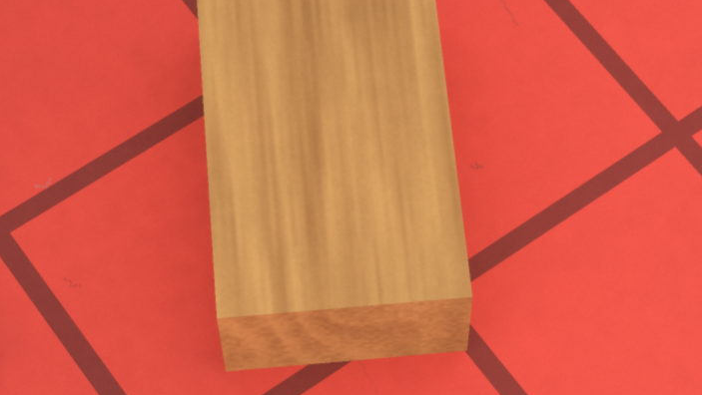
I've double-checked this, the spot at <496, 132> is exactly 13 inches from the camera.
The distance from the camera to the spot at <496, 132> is 13 inches.
